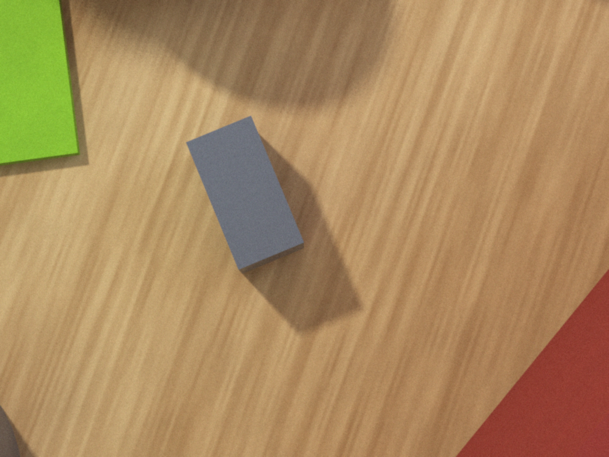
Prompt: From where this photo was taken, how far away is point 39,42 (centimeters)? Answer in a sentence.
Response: It's roughly 38.4 centimetres from the lens.

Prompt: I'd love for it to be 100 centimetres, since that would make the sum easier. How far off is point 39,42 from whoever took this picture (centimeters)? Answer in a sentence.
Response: Its depth is about 38.4 centimetres.

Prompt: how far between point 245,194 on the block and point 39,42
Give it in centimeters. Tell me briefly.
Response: Estimated: 8.5 centimetres.

